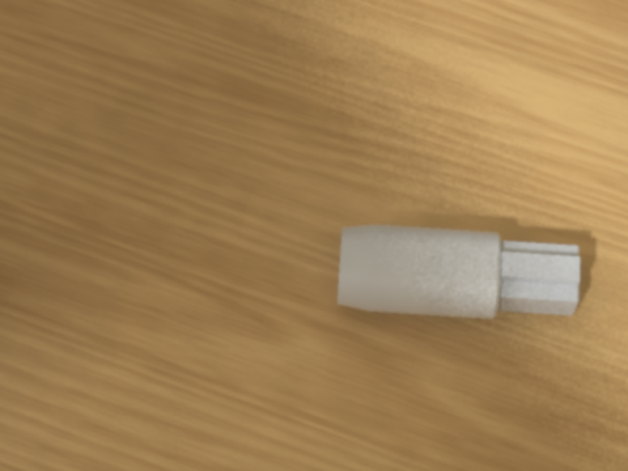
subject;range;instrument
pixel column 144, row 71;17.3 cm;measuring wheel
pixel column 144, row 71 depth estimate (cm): 17.3
